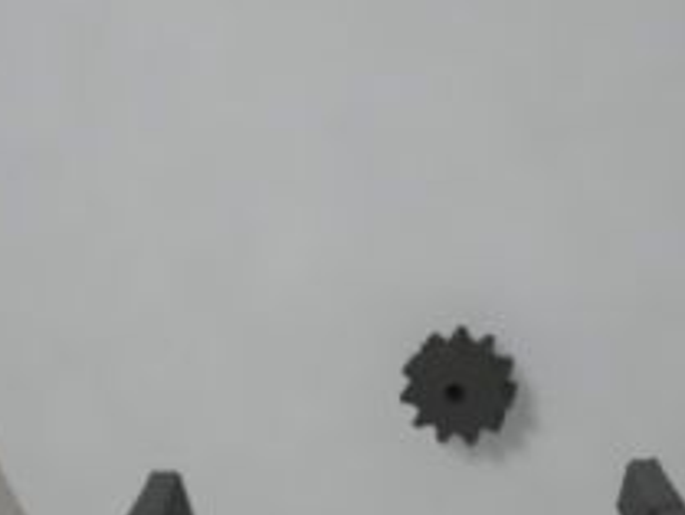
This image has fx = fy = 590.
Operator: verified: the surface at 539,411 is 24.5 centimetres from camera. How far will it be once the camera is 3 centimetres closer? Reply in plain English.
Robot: Going by the figure you gave, it's 21.5 centimetres.
